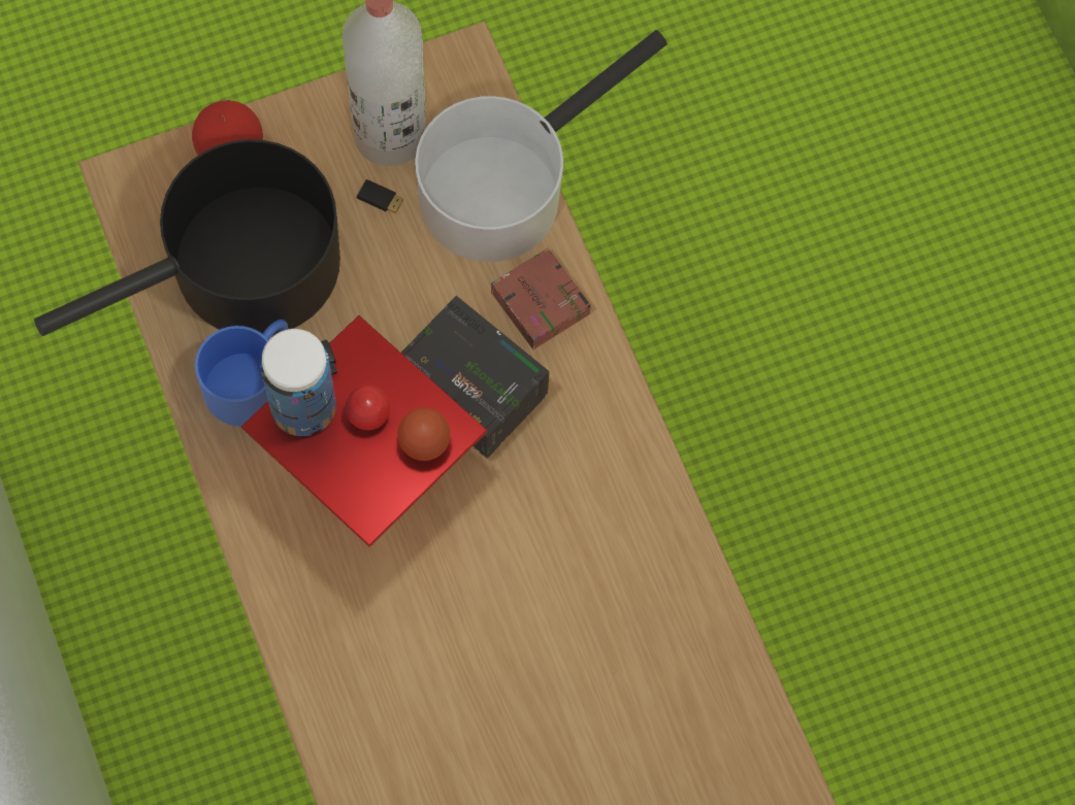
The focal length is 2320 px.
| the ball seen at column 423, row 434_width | 6 cm |
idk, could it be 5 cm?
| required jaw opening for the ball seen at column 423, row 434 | 6 cm |
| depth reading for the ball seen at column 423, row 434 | 245 cm |
